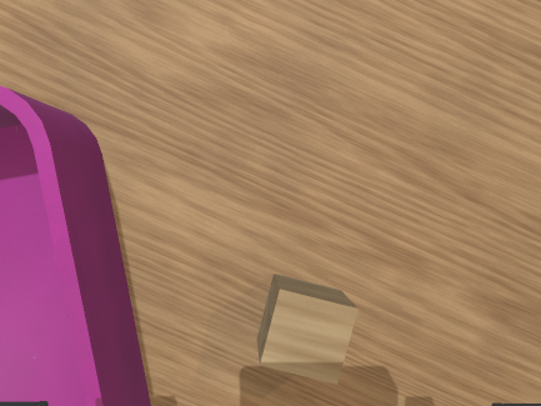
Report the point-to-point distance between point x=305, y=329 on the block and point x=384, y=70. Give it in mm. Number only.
117
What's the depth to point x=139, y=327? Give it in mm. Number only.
212
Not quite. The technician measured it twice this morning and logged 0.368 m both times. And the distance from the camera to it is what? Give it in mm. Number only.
368
